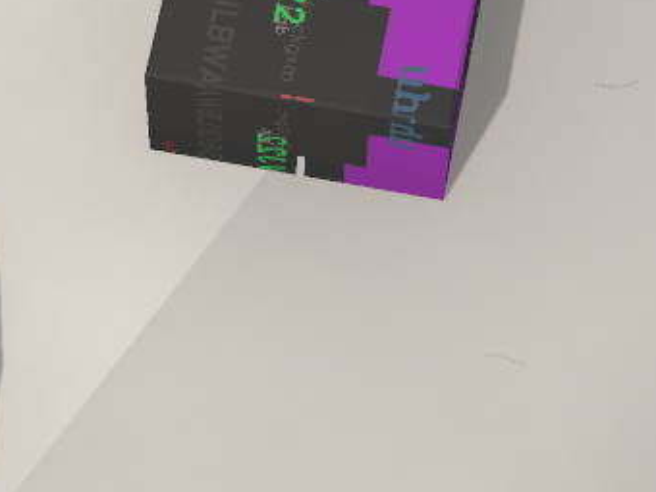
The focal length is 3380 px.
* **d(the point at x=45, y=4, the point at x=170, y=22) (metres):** 0.047
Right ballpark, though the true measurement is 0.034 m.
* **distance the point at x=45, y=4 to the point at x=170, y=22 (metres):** 0.034
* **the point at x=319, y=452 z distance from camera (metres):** 0.455
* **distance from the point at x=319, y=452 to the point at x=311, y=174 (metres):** 0.041
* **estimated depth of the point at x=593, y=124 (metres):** 0.476
